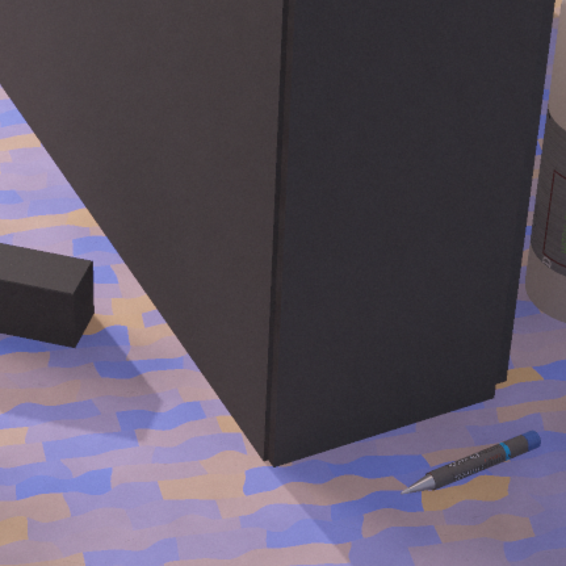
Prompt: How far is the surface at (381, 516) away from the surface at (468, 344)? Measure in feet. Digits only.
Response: 0.4

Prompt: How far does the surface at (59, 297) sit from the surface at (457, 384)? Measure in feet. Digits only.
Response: 0.9

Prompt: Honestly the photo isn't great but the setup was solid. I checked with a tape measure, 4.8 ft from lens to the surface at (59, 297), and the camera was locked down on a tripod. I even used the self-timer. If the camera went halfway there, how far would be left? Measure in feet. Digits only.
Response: 2.4

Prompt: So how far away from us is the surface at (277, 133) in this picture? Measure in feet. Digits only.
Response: 4.1

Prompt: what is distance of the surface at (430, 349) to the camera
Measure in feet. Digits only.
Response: 4.6

